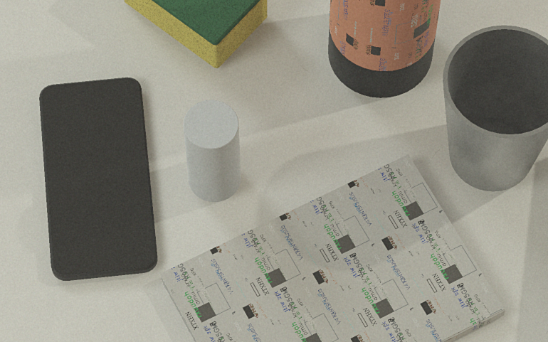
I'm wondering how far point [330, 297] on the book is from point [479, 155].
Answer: 0.14 metres.
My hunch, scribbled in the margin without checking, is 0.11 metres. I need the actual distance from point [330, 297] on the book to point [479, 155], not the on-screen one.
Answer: 0.14 metres.
